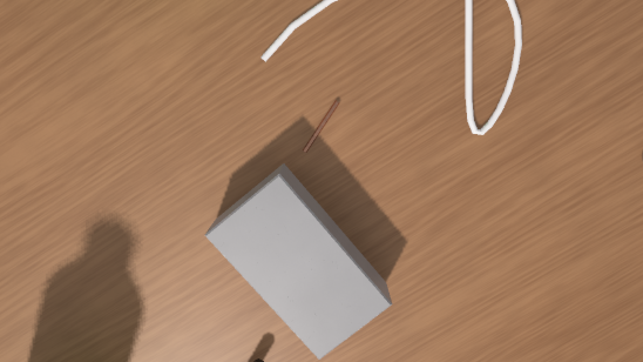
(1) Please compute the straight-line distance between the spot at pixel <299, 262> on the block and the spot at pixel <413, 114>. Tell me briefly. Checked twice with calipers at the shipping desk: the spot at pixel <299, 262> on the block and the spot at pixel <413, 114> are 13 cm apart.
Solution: 13 cm
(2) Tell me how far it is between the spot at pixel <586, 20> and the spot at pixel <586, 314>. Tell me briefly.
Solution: I get 21.9 cm.
